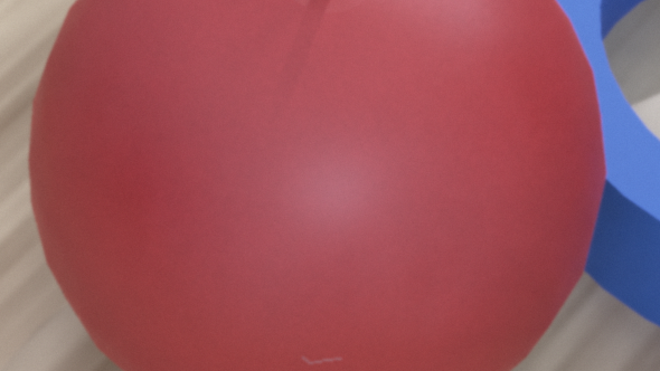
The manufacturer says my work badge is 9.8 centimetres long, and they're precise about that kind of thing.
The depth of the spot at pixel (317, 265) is 33 centimetres.
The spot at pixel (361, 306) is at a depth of 33.2 centimetres.
